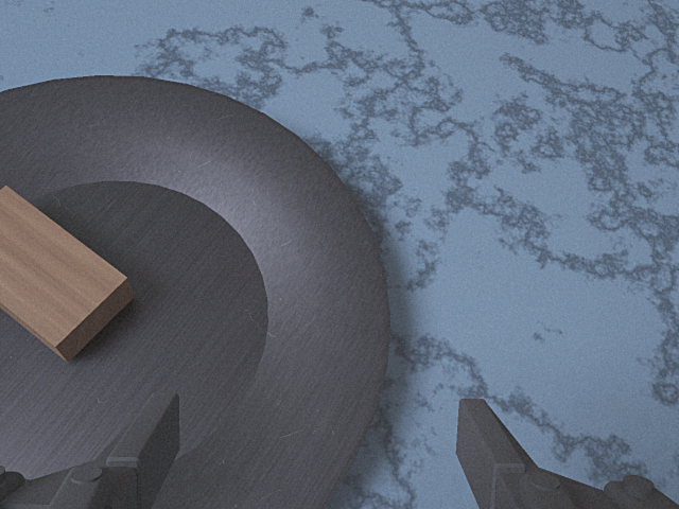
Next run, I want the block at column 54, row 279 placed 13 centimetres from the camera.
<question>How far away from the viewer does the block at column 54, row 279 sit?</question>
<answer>about 24 centimetres</answer>
